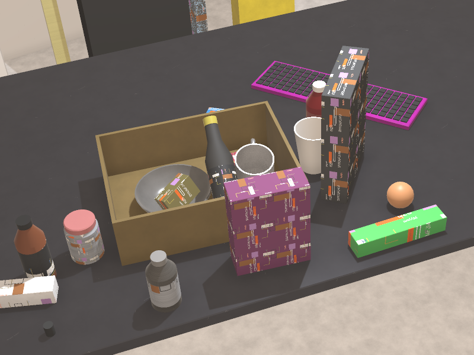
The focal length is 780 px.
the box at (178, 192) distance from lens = 5.3 ft
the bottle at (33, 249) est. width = 0.2 ft
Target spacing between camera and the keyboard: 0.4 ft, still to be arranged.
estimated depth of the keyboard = 6.4 ft
